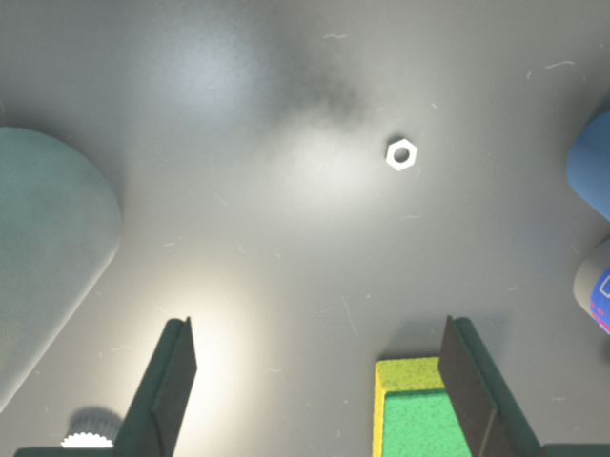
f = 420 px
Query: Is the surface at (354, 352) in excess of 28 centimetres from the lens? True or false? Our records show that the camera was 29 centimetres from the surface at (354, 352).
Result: True
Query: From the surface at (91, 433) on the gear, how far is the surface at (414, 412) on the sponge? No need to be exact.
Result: 22 centimetres
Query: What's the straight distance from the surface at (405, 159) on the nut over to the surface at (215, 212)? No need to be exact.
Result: 11 centimetres
